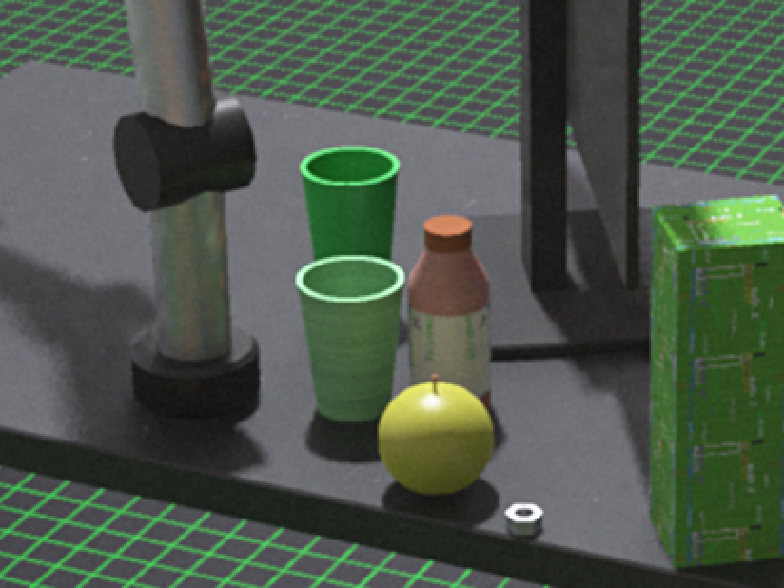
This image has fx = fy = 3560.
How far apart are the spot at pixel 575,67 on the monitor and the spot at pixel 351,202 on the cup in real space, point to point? 0.6 feet
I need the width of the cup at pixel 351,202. 0.2 feet
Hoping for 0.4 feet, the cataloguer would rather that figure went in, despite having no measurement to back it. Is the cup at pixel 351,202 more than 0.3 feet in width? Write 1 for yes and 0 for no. 0
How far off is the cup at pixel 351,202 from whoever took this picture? 7.8 feet
